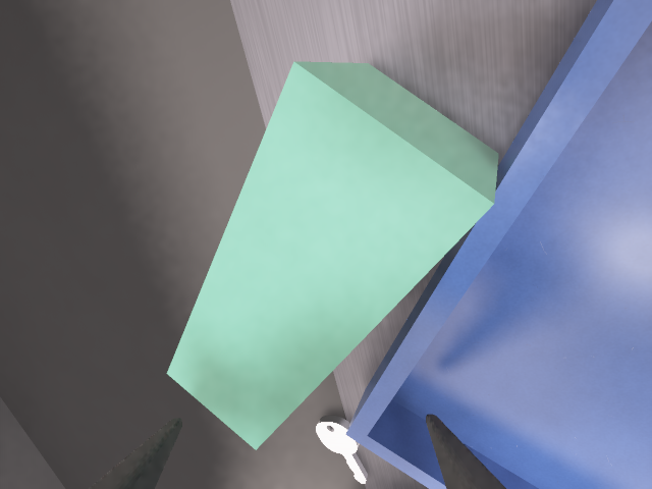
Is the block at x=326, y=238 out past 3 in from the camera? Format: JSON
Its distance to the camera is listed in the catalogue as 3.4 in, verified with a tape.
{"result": true}
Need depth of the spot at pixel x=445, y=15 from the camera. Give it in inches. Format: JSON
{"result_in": 3.8}
